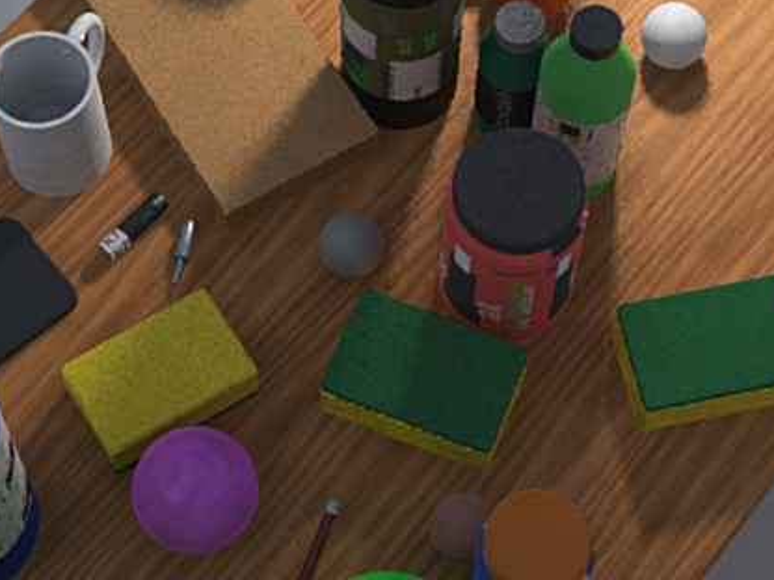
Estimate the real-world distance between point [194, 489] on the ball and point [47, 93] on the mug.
roughly 30.3 cm

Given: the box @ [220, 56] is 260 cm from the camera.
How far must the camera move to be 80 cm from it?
180 cm

